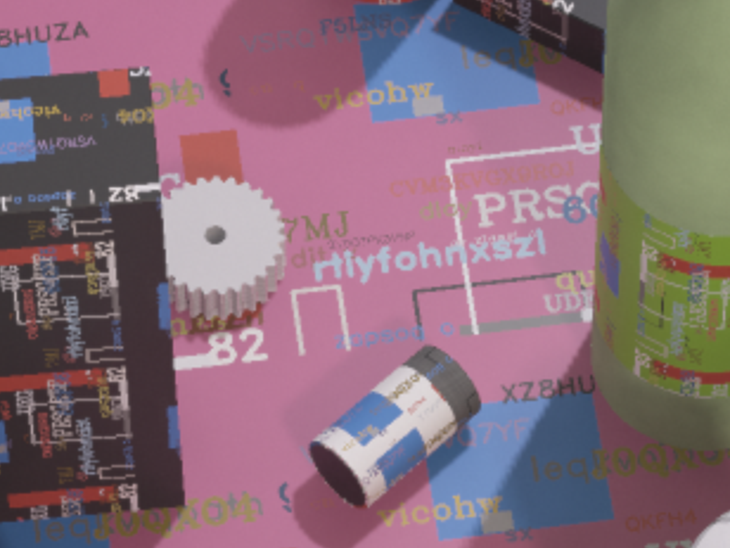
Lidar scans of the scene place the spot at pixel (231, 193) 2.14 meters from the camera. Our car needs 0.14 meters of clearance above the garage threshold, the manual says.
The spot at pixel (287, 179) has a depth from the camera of 2.17 meters.
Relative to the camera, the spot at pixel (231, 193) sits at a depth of 2.14 meters.
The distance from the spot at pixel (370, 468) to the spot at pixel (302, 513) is 0.04 meters.
